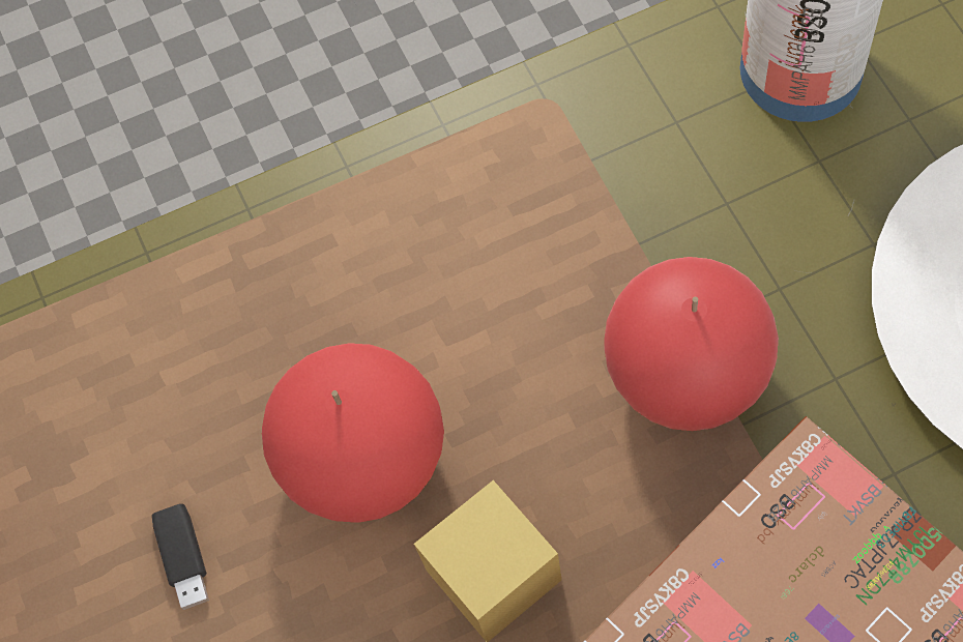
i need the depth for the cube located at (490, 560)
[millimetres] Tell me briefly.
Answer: Somewhere near 624 mm.
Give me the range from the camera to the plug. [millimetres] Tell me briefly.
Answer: The camera is 662 mm from the plug.
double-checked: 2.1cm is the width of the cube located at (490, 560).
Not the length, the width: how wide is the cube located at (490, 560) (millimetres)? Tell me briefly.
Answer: 21 mm wide.
